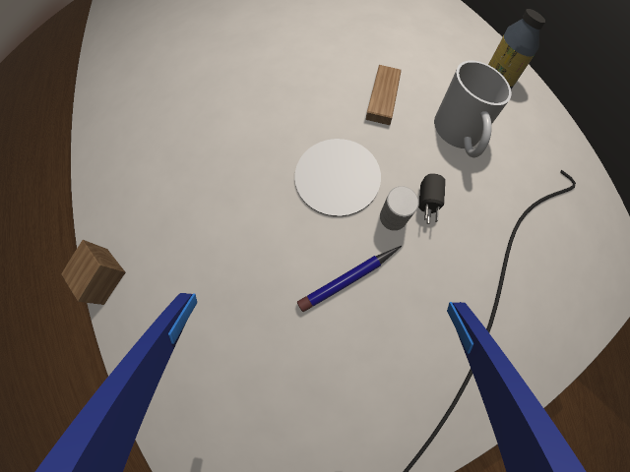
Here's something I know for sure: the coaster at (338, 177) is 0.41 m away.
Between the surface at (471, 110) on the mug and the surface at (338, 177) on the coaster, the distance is 0.2 m.
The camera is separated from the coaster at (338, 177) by 0.41 m.
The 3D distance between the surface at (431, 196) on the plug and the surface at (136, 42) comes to 0.74 m.
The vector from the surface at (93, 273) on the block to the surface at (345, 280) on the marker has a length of 0.34 m.
